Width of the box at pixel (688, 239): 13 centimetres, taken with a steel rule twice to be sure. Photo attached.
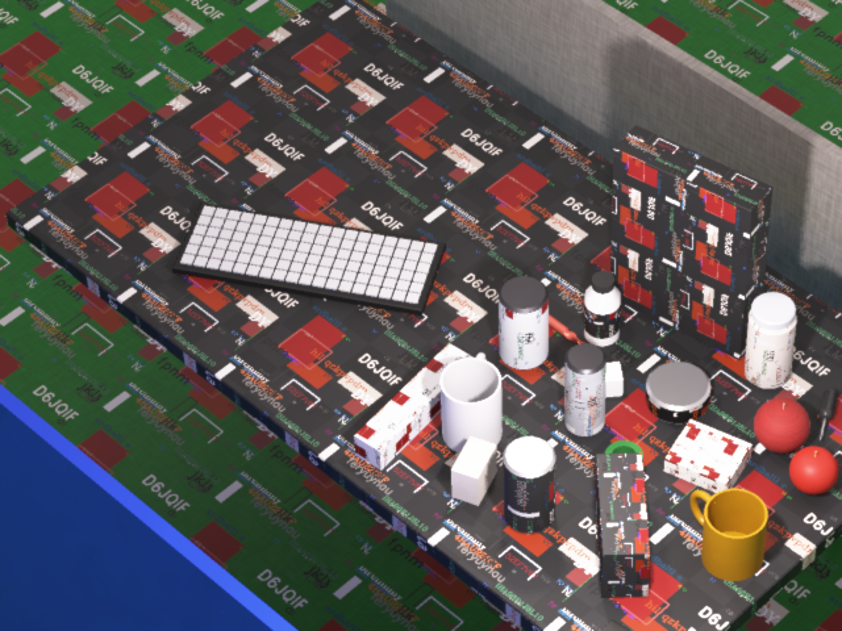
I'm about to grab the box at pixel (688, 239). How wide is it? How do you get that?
Actual size = 13.0 cm, as given
So the width is 13.0 cm.
